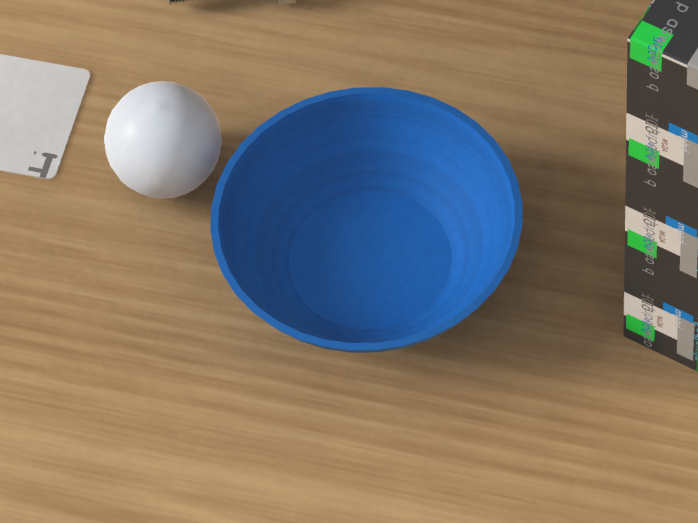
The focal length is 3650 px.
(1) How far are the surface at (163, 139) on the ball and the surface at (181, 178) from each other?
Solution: 2cm
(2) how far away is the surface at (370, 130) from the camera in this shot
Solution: 143cm
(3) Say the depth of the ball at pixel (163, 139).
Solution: 141cm
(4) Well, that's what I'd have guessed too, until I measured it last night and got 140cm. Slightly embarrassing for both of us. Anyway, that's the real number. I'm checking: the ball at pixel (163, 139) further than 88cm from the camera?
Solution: yes
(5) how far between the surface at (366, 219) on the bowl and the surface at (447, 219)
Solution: 3cm
